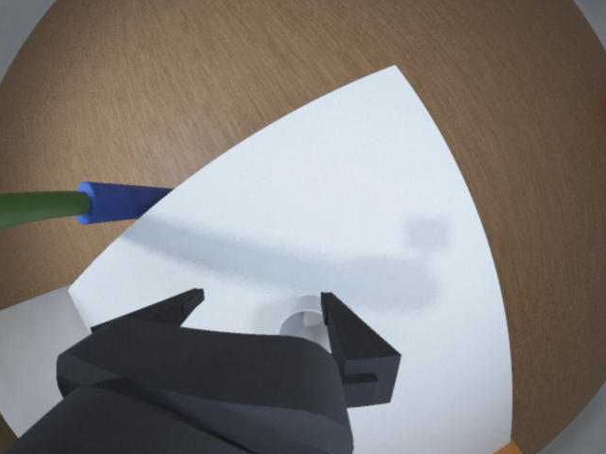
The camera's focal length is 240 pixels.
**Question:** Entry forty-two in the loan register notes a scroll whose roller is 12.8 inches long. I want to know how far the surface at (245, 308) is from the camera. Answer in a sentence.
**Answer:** The camera is 14.5 inches from the surface at (245, 308).

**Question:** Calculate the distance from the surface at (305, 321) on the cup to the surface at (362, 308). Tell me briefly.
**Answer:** Just about 3.6 inches.

